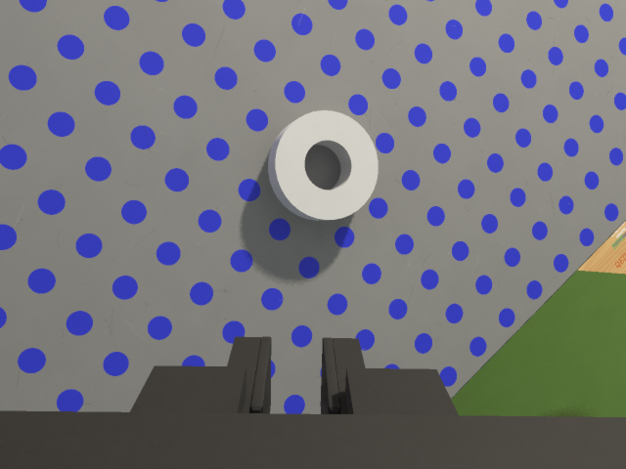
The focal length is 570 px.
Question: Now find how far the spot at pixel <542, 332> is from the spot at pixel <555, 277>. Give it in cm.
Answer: 57.9 centimetres

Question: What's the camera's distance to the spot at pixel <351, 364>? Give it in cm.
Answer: 10.8 centimetres

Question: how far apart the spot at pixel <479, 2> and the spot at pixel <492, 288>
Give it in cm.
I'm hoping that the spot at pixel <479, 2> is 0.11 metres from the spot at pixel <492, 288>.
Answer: 21.3 centimetres

